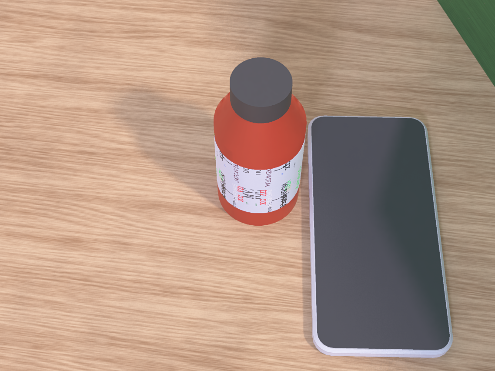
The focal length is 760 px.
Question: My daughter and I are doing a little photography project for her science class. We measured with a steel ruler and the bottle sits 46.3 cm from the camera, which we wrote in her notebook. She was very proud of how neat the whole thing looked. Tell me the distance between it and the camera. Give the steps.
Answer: Depth = 46.3 cm (from the question)
There's nothing to calculate: the depth is 46.3 cm.
